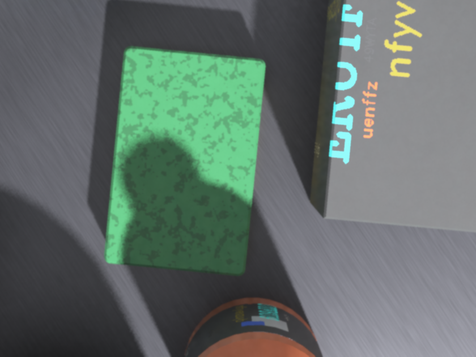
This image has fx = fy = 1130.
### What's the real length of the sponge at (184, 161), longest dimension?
Roughly 8.9 centimetres.

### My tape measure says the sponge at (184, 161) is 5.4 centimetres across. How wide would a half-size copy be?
Going by the figure you gave, it's 2.7 centimetres.

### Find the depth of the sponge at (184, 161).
43 centimetres from the camera.

